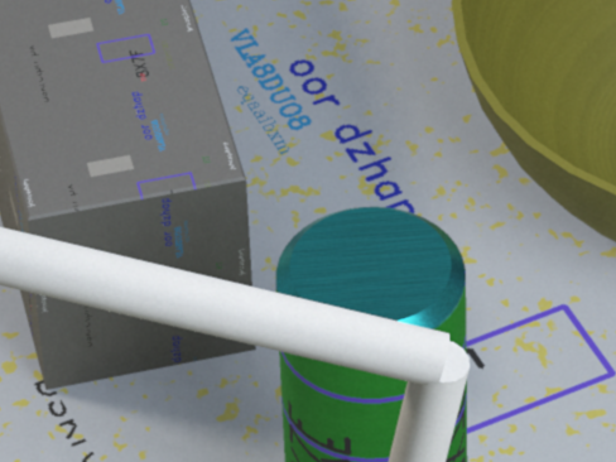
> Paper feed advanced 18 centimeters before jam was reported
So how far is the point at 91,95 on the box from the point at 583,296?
17 centimeters
